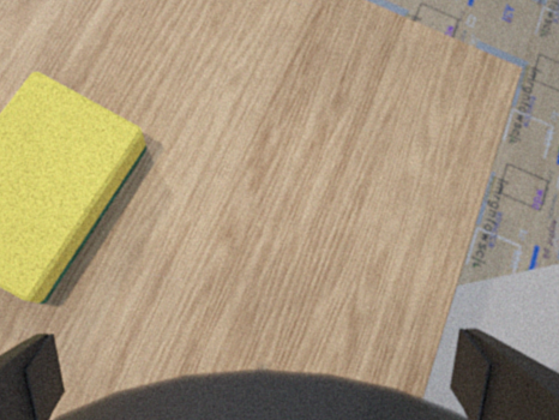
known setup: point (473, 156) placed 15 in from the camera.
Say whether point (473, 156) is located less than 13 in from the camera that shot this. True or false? false
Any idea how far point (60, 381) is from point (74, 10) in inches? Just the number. 13
